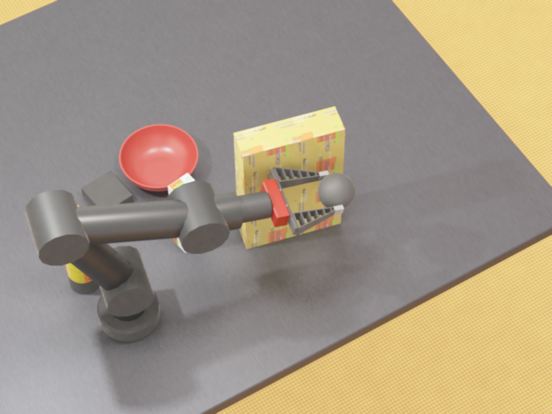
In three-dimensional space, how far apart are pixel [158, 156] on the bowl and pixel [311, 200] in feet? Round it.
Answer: 1
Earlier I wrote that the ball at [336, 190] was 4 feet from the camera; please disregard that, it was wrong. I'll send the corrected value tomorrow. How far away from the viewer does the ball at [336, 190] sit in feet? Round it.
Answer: 9
